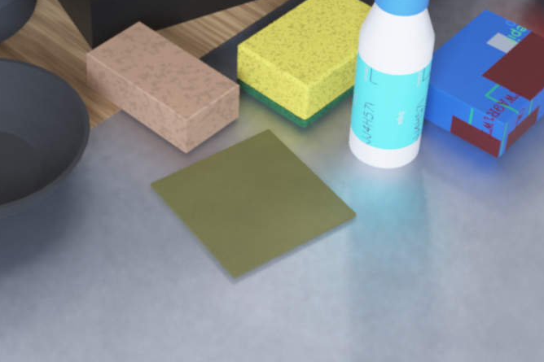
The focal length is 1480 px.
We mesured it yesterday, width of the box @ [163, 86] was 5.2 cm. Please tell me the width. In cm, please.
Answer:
5.2 cm wide.
